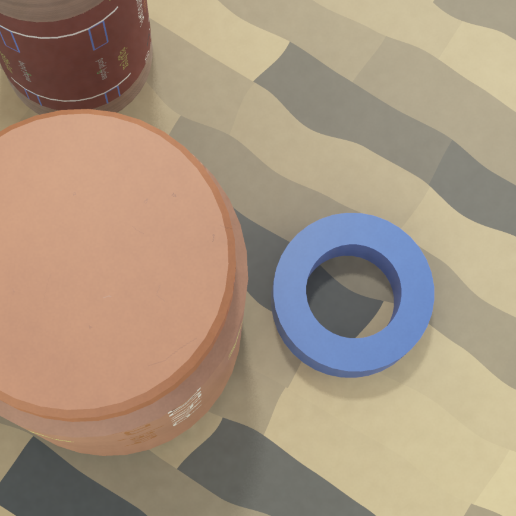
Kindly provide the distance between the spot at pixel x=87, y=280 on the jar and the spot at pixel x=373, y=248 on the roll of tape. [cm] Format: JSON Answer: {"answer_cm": 13.4}
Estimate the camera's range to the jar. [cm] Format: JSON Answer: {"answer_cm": 33.6}
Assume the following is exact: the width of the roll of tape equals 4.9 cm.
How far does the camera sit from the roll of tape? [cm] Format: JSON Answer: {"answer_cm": 40}
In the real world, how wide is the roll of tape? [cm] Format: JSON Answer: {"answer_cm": 4.9}
